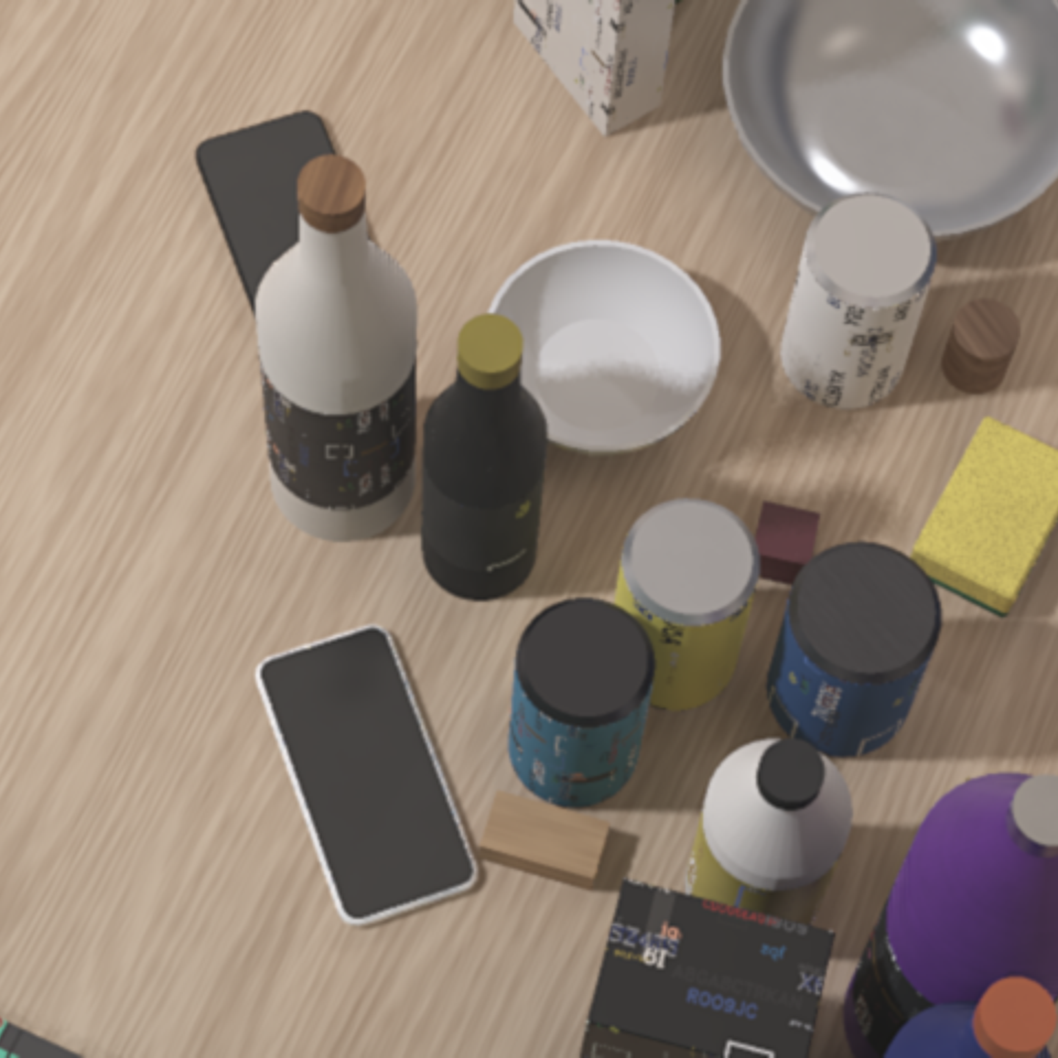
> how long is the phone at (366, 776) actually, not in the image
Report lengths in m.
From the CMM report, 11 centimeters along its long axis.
0.11 meters
